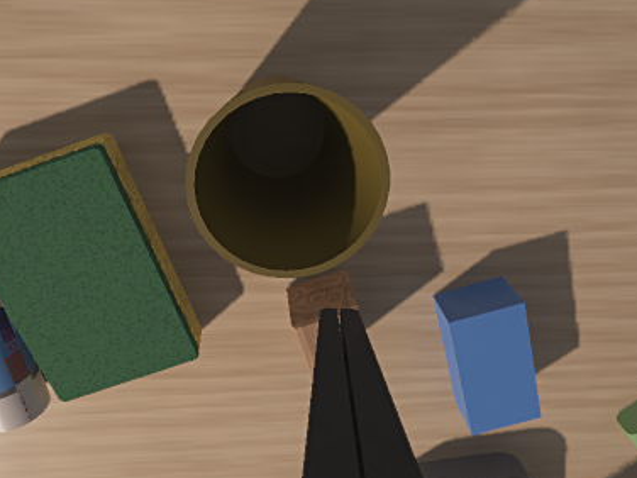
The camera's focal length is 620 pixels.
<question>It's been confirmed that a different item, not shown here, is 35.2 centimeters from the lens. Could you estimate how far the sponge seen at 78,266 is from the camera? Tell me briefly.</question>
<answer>Roughly 27.6 centimeters.</answer>
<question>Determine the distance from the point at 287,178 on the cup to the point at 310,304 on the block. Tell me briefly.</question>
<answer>Approximately 6 centimeters.</answer>
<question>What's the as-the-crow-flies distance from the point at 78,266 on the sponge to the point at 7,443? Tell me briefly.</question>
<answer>The distance is about 13.5 centimeters.</answer>
